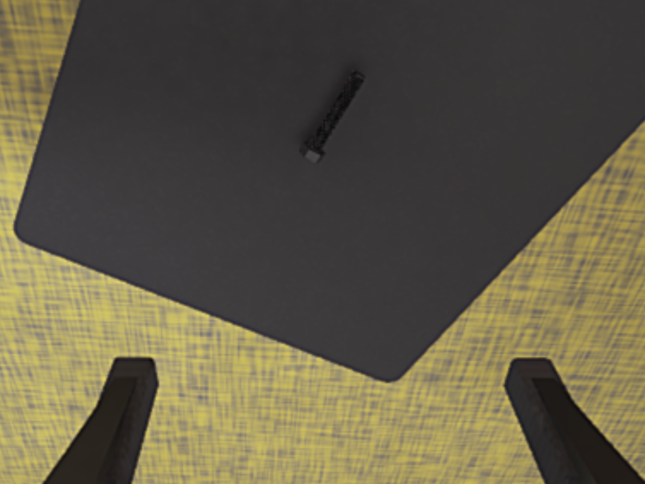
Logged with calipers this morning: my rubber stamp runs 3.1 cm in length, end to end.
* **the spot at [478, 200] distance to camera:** 24.5 cm
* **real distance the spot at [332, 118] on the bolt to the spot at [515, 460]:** 27.7 cm
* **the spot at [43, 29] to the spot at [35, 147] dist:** 5.3 cm
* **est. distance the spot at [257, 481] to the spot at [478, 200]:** 25.3 cm
